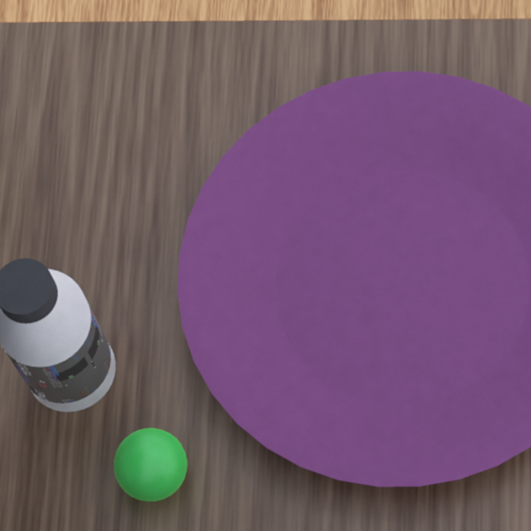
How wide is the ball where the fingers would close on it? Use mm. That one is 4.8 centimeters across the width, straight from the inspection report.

48

